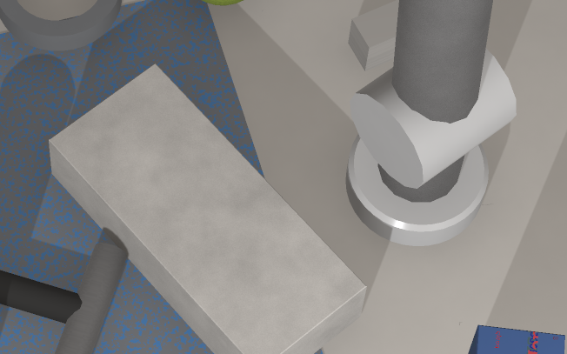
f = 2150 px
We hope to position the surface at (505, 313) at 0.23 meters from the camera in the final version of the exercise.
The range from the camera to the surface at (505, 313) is 1.68 meters.
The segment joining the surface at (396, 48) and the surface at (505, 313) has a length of 0.27 meters.
